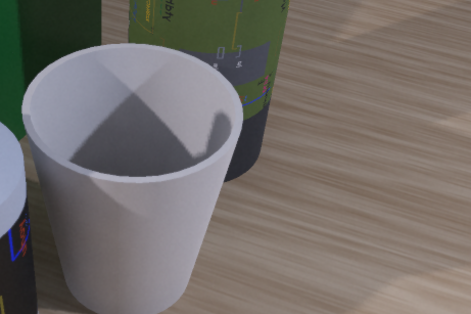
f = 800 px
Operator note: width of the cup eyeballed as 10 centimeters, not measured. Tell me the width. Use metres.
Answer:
roughly 0.077 meters
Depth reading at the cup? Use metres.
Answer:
roughly 0.363 meters
